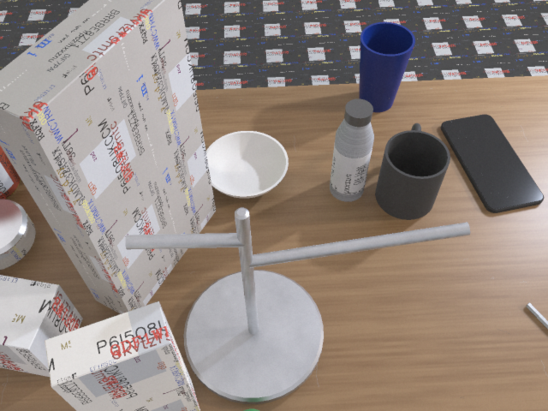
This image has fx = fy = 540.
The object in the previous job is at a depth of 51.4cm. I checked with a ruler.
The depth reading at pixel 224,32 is 210.7cm.
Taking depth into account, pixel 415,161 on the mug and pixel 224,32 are 159.5cm apart.
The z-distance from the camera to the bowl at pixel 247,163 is 71.8cm.
